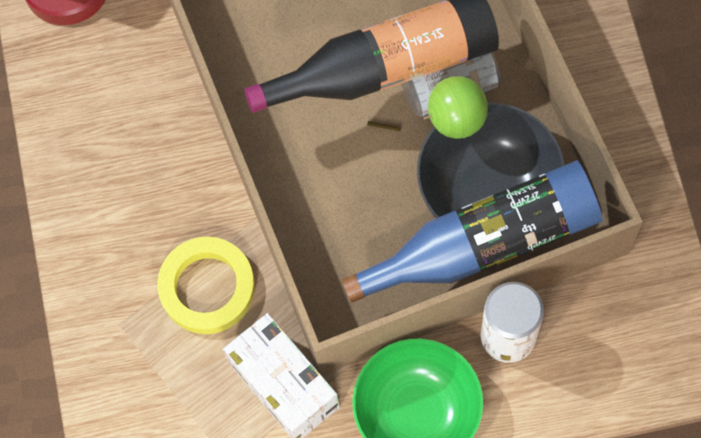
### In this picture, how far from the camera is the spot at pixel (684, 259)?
6.4 feet

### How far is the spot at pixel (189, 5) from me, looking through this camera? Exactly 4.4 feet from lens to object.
4.4 feet

